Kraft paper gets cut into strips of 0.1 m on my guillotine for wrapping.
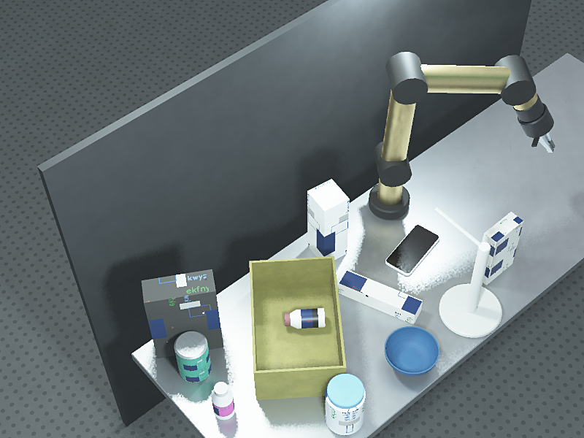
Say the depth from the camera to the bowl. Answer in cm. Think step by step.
True size ≈ 12.3 cm
Opposite edges: (385, 351), (439, 351)
Size in the image = 439 − 385 = 54 px
Focal length ≈ 970 px
Distance from the camera = focal length × true size / size in the image = 970 × 12.3 / 54 = 220.9 cm
